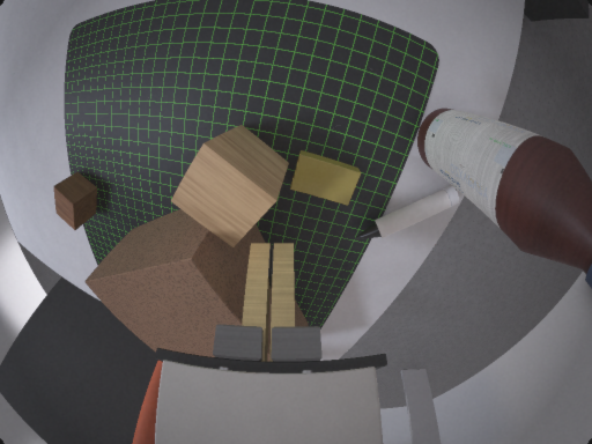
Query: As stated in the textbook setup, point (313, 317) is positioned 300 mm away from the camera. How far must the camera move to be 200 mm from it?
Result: 100 mm
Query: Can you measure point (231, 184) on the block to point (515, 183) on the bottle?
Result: ~145 mm
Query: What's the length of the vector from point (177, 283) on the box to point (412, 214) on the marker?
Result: ~197 mm
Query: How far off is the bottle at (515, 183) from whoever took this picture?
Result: ~67 mm
